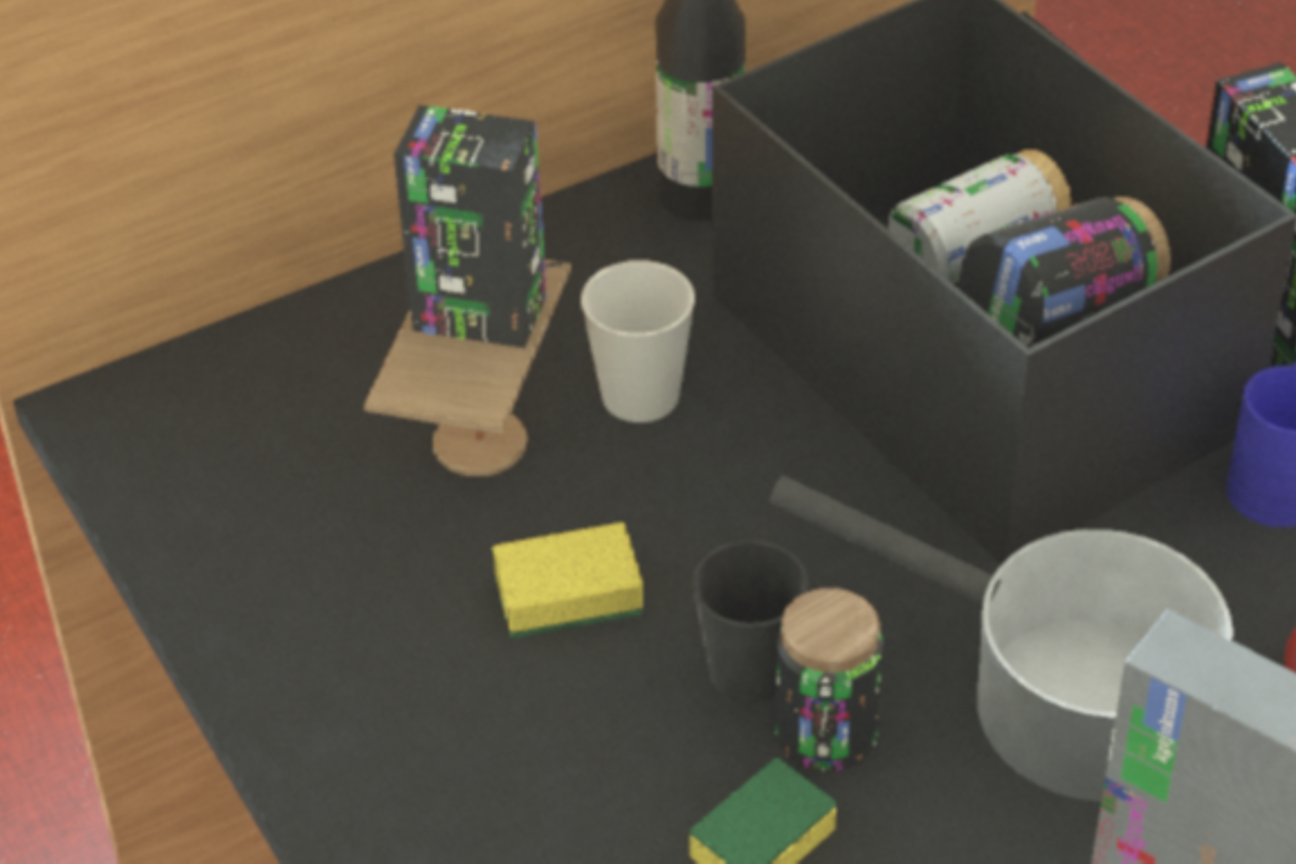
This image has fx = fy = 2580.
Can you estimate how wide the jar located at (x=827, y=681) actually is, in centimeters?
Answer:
7cm
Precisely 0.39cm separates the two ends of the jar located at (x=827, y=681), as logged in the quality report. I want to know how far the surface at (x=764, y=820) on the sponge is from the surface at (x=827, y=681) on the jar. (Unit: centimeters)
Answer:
10cm
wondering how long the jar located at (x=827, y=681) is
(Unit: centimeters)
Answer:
About 13cm, going by the photo. Is 0.39cm a typo?
